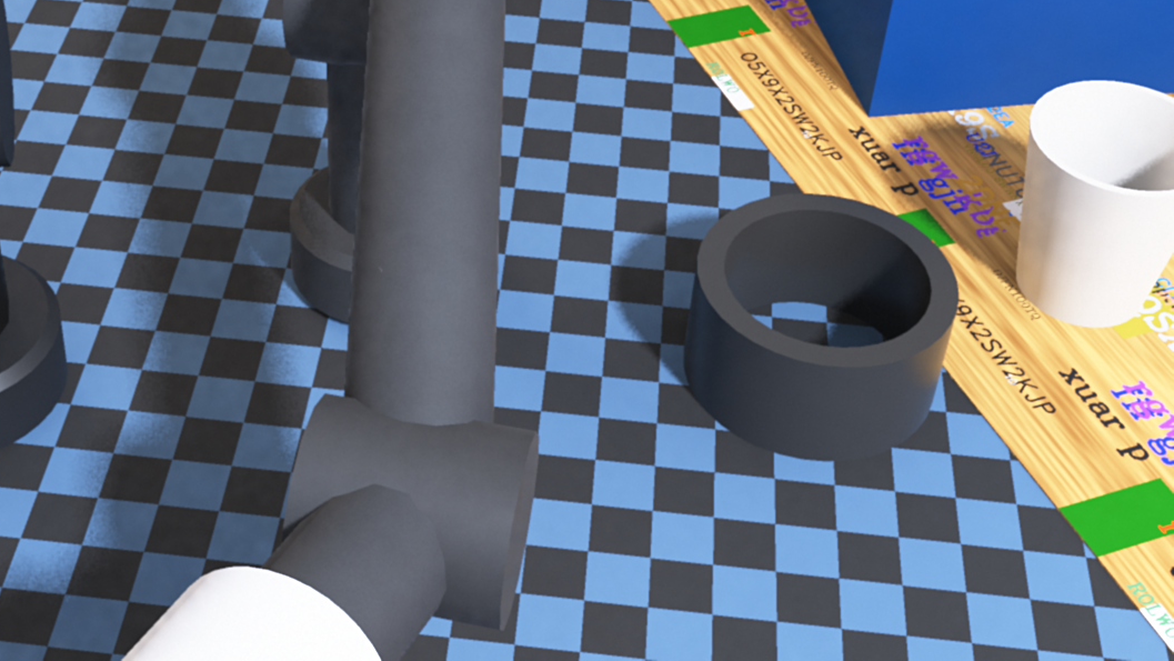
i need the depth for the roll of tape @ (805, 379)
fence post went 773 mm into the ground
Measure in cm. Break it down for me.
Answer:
True span: about 9.3 cm
Edge pixels: (690, 301), (945, 352)
Span in pixels = sqrt((945 - 690)^2 + (352 - 301)^2) = 260 px
Focal length: about 1930 px
Depth = focal length * true span / span in pixels = 1930 * 9.3 / 260 = 69.0 cm
